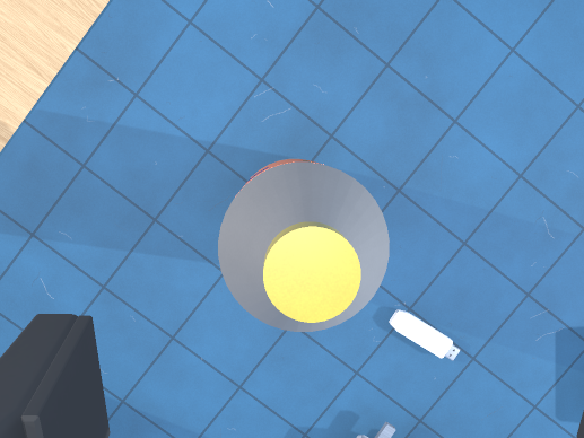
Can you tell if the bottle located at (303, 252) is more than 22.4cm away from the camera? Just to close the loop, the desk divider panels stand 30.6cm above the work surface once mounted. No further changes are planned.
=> no
